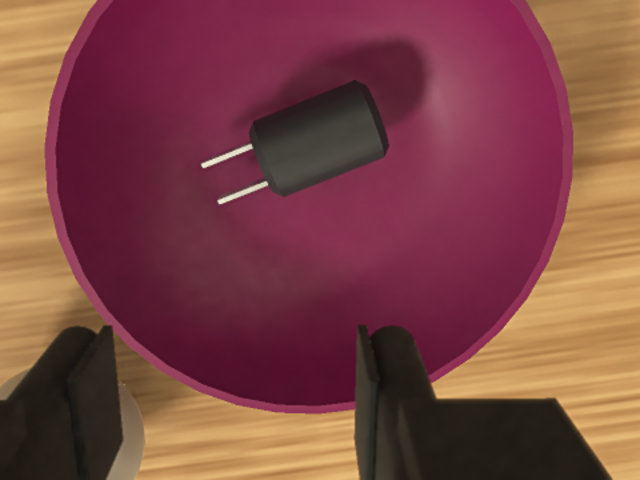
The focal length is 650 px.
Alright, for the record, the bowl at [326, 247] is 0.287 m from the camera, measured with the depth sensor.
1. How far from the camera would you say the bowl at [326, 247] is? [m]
0.287 m.
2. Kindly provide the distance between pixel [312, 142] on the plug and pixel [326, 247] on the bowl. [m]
0.062 m.
